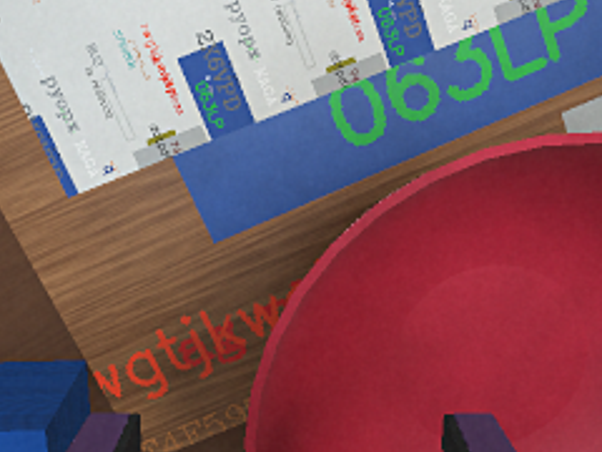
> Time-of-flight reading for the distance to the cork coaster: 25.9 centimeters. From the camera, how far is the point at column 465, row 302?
About 23.4 centimeters.
